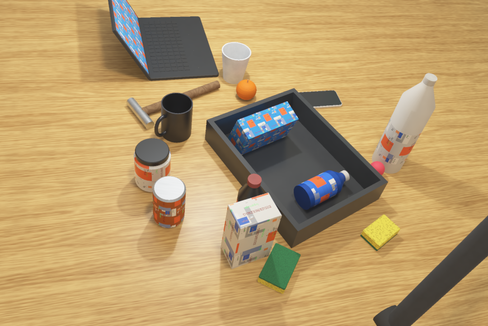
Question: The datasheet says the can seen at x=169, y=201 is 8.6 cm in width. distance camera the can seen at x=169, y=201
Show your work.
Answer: True size ≈ 8.6 cm (from the question)
Edge pixels: (152, 202), (185, 202)
Apparent size = 185 - 152 = 33 px
Focal length ≈ 490 px
Depth = focal length * true size / apparent size = 490 * 8.6 / 33 = 127.7 cm
